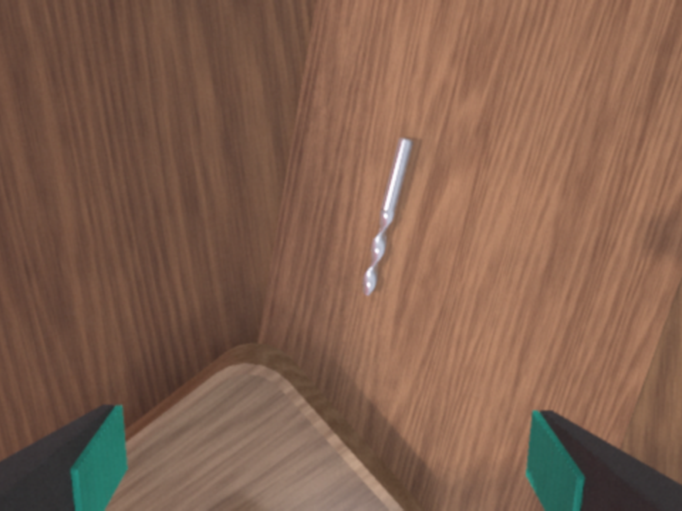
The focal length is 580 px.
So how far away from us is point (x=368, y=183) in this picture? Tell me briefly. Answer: Point (x=368, y=183) has a depth from the camera of 31.4cm.
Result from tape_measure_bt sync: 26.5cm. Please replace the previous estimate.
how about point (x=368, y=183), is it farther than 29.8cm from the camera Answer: No
